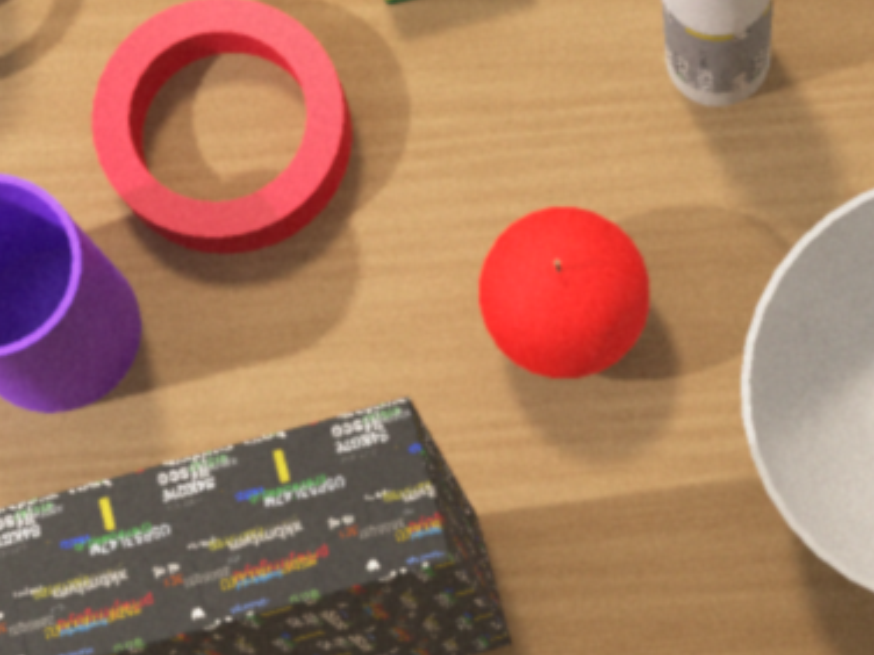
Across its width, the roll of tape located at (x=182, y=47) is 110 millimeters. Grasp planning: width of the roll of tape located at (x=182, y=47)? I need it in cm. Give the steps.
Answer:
Physical span ≈ 11.0 cm, as given
Answer: 11.0 cm
